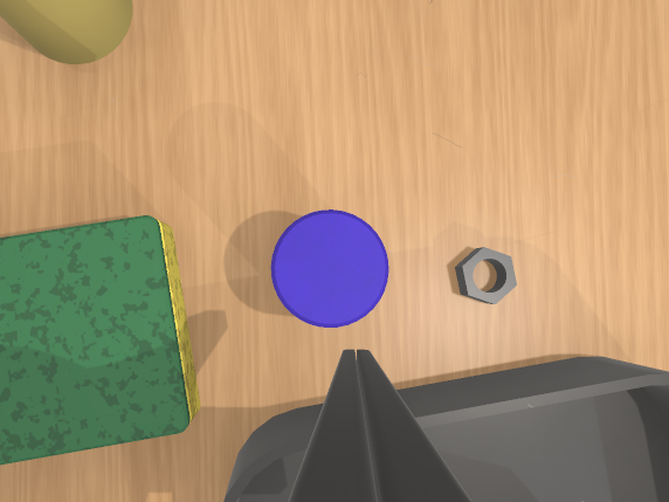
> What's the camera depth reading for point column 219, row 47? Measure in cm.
The depth at point column 219, row 47 is 22.6 centimeters.
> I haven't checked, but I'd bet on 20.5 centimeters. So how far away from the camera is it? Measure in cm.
Relative to the camera, point column 219, row 47 sits at a depth of 22.6 centimeters.
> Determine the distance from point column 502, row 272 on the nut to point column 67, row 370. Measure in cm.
A straight line from point column 502, row 272 on the nut to point column 67, row 370 would be 16 centimeters long.
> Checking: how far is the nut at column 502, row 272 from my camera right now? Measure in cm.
The nut at column 502, row 272 has a depth from the camera of 22.4 centimeters.
